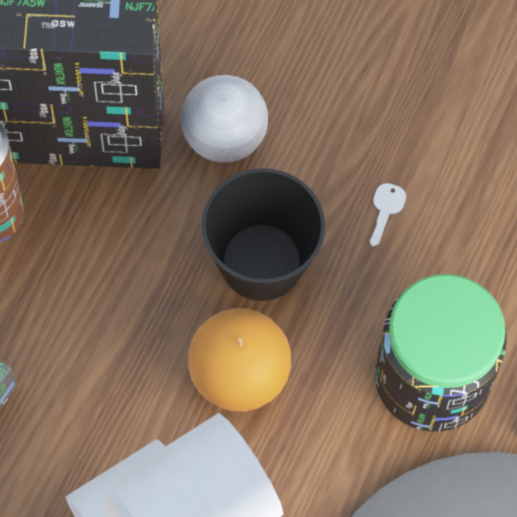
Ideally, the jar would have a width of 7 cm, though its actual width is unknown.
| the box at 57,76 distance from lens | 150 cm. |
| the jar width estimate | 8 cm. |
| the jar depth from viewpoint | 147 cm. |
